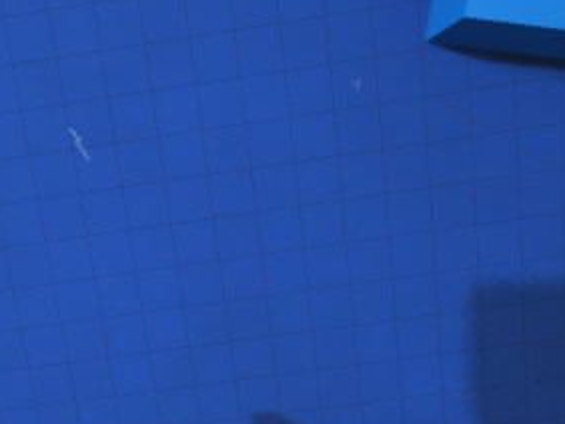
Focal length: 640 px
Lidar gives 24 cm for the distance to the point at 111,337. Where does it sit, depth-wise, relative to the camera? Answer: 24 cm
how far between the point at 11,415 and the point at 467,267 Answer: 18.9 cm
